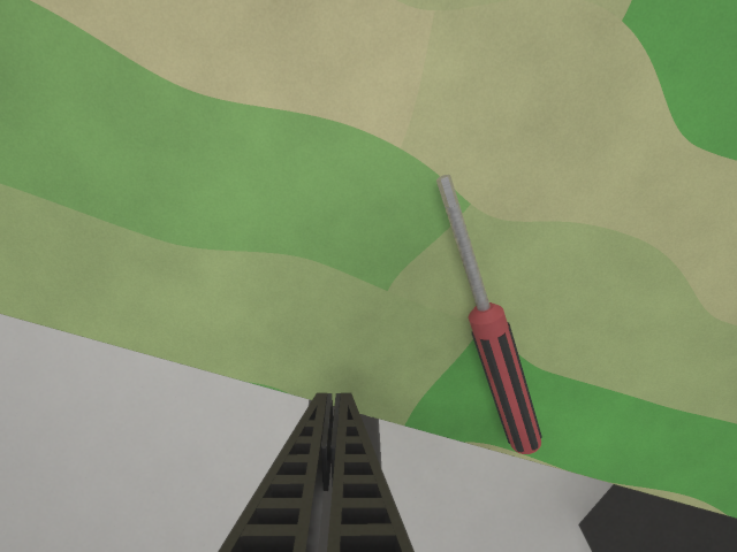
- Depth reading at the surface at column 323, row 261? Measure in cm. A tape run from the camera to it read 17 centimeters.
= 17
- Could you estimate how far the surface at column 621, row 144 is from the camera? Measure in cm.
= 15
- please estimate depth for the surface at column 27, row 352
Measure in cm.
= 121
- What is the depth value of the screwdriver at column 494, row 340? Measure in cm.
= 17
